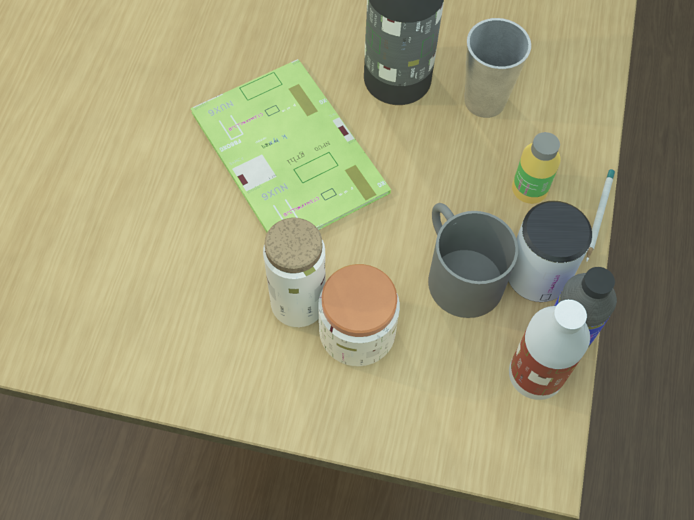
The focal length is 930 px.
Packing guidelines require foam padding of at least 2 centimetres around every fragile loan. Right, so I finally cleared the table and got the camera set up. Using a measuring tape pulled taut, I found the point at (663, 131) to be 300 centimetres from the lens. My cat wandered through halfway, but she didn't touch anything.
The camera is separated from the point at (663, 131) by 300 centimetres.
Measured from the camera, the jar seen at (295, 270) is 123 centimetres away.
